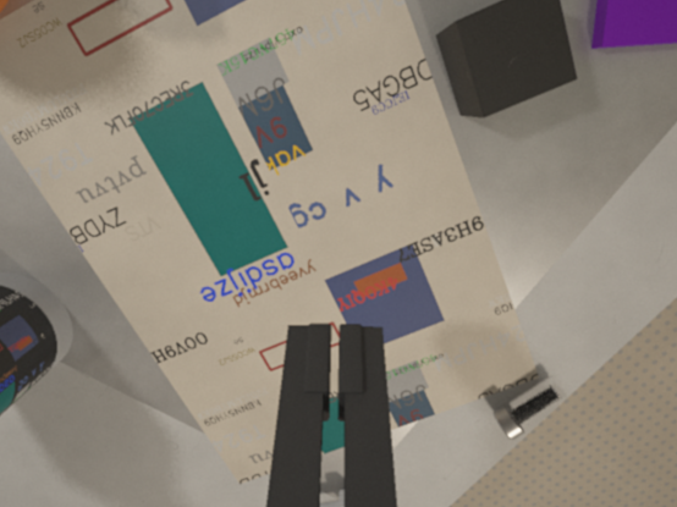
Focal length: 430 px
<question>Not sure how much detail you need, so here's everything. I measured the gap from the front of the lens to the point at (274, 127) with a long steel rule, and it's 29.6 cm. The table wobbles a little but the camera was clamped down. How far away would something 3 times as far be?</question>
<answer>Going by the figure you gave, it's 88.8 cm.</answer>
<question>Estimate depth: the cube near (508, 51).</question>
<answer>It's 23.2 cm away.</answer>
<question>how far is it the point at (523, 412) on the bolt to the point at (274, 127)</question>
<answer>It comes to 29.6 cm.</answer>
